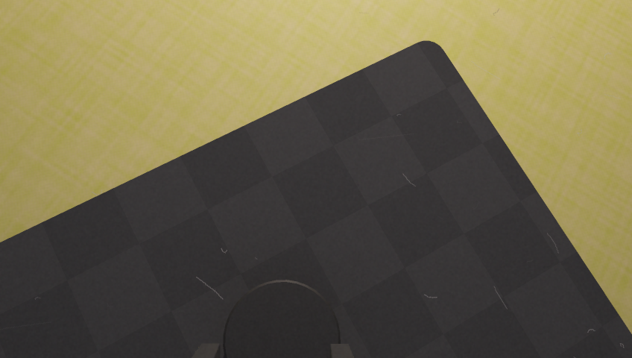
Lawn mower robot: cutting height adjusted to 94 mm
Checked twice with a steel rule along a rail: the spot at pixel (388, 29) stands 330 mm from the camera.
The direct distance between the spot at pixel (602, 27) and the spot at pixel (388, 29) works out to 142 mm.
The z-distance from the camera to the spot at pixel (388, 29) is 330 mm.
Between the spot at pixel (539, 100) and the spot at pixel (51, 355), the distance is 310 mm.
